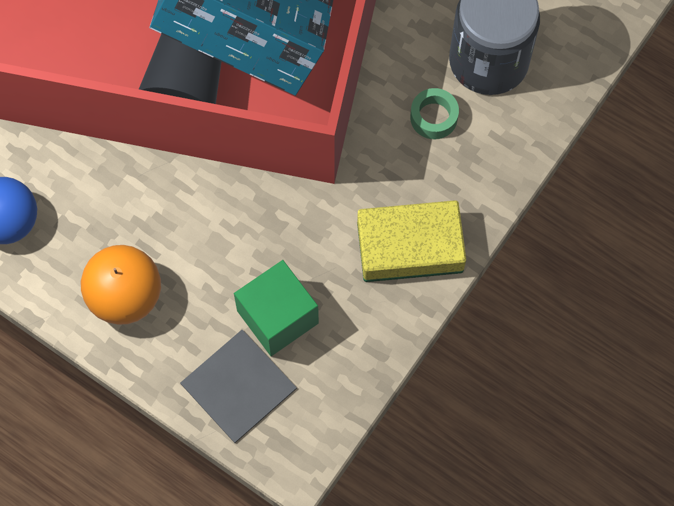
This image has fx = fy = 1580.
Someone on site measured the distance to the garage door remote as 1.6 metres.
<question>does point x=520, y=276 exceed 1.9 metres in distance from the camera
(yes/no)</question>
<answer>Yes.</answer>
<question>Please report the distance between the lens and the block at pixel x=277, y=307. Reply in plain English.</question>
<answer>The distance between the lens and the block at pixel x=277, y=307 is 1.5 metres.</answer>
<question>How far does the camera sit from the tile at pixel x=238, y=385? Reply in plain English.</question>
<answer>Along the camera's viewing axis, the tile at pixel x=238, y=385 is 1.53 metres out.</answer>
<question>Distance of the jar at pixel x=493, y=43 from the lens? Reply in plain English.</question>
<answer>The z-distance from the camera to the jar at pixel x=493, y=43 is 1.53 metres.</answer>
